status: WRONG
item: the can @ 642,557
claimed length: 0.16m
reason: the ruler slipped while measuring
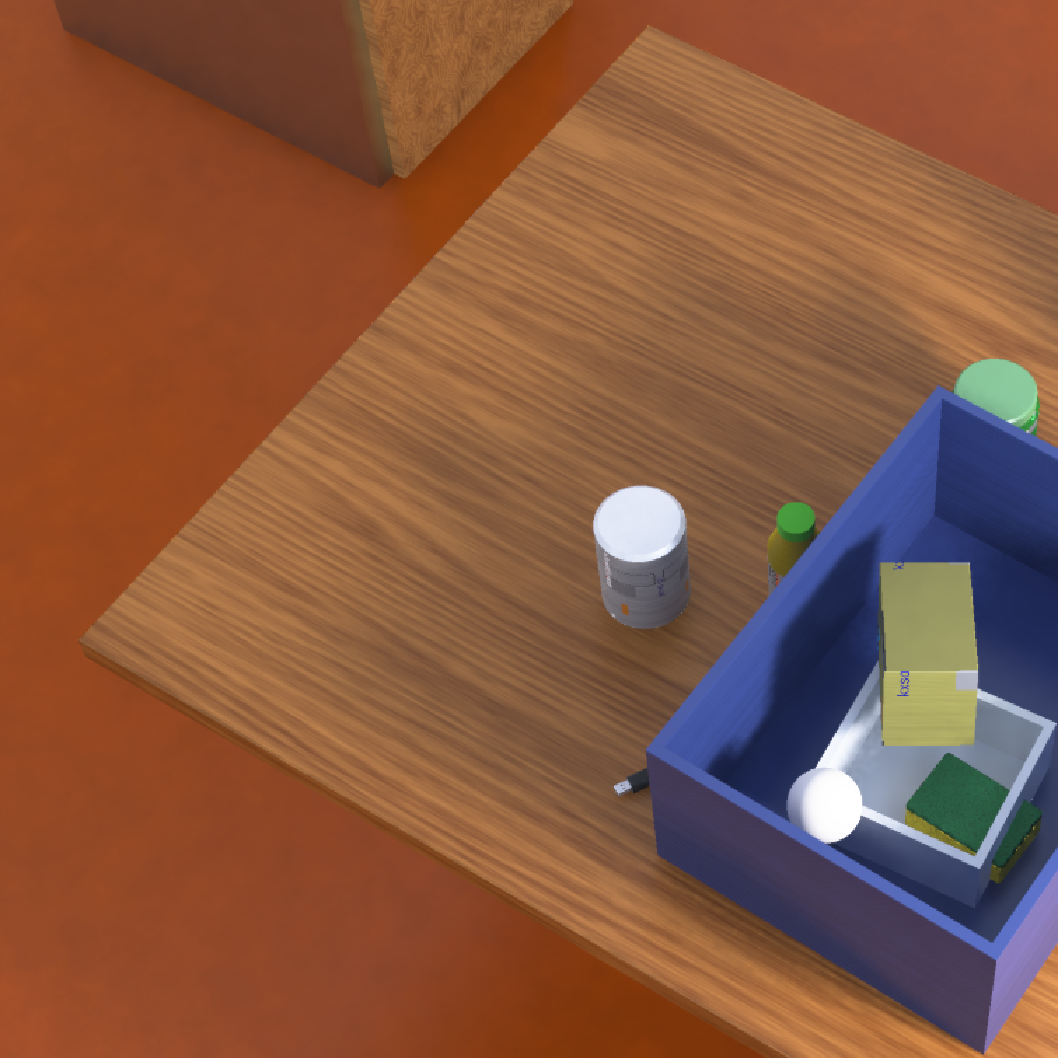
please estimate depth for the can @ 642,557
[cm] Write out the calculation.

Real span ≈ 12.2 cm
Opposite edges: (635, 487), (651, 628)
Apparent span = sqrt((651 - 635)^2 + (628 - 487)^2) = 142 px
Focal length ≈ 2540 px
Distance from the camera = focal length * real span / apparent span = 2540 * 12.2 / 142 = 218.2 cm
